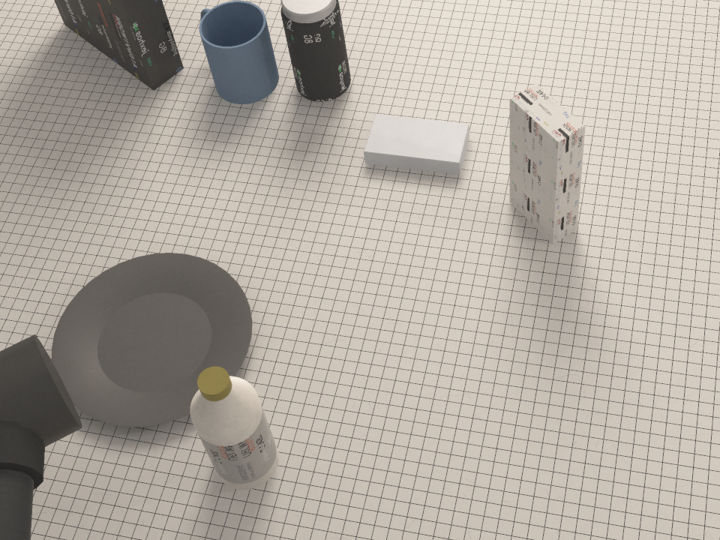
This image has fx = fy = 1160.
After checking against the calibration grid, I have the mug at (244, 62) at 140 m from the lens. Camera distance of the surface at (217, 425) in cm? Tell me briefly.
Around 108.7 centimeters.
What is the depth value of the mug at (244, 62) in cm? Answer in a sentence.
That 140 m doesn't fit this picture. I'd estimate 144 centimeters.
